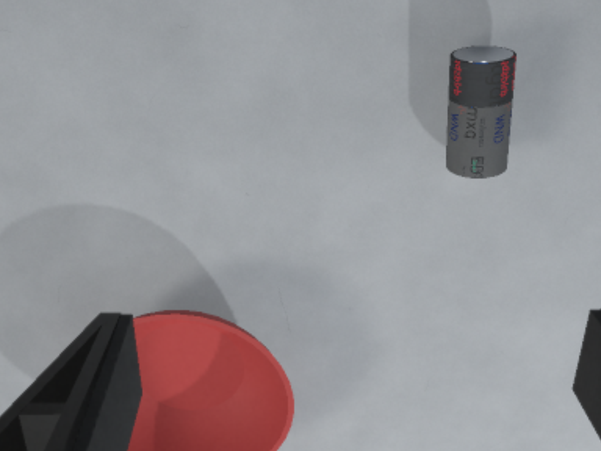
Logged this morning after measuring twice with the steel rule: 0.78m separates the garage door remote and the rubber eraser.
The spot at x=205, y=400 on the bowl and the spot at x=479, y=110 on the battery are 0.215m apart.
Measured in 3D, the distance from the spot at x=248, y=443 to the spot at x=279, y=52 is 0.207m.
